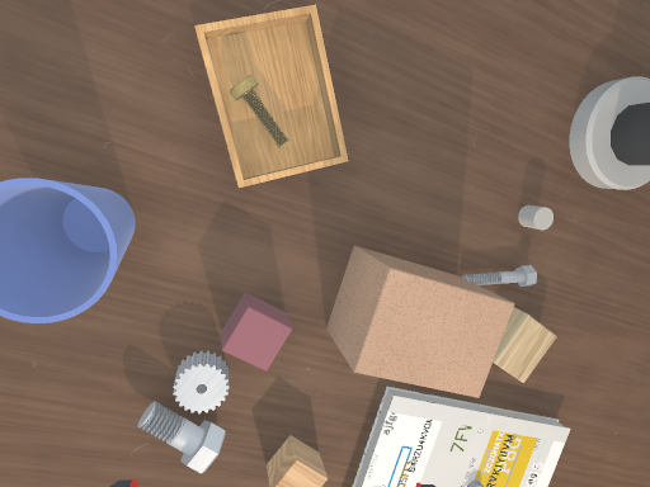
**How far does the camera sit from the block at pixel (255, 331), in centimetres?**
29.2

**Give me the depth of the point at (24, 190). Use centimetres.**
20.4

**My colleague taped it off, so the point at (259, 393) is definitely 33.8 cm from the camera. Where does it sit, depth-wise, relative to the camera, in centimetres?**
33.8

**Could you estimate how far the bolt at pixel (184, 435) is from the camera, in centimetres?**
30.5

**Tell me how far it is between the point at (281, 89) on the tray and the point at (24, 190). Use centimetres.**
16.6

